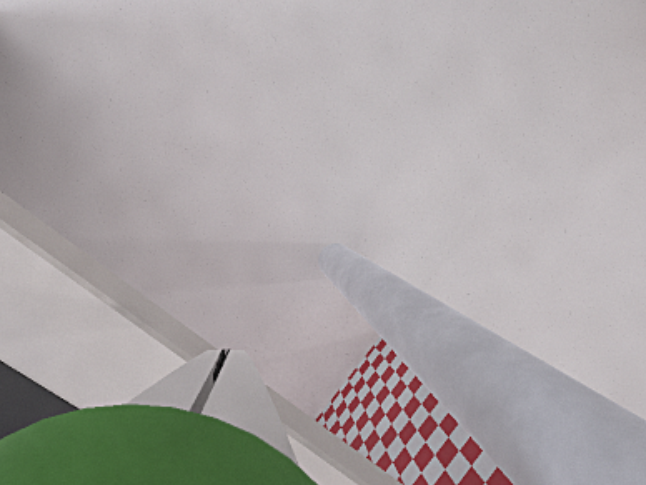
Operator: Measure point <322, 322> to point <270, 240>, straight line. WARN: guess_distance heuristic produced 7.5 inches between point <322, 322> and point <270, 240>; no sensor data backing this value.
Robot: ~9.8 inches.
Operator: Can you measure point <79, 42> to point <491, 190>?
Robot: ~42.7 inches.
